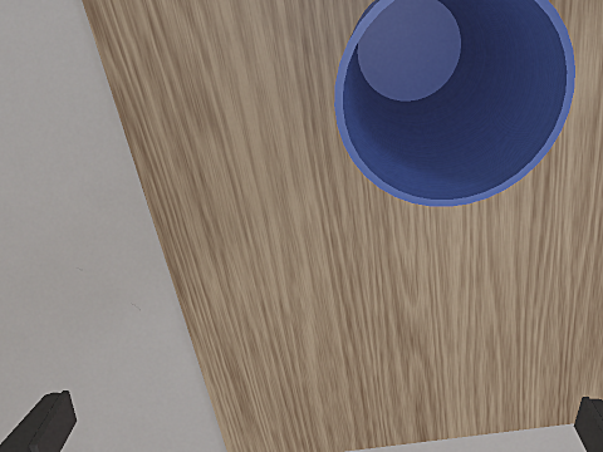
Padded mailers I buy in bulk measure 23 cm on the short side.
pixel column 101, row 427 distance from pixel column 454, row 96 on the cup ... 34.8 cm
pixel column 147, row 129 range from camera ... 31.3 cm
